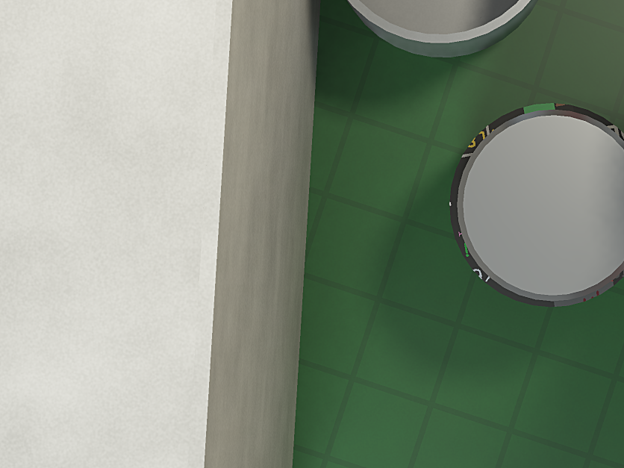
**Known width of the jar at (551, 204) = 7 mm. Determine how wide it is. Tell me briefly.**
It looks closer to 7 centimetres, so I'd double-check that 7 mm.

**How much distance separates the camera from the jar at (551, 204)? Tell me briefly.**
Estimated at 85.1 centimetres.

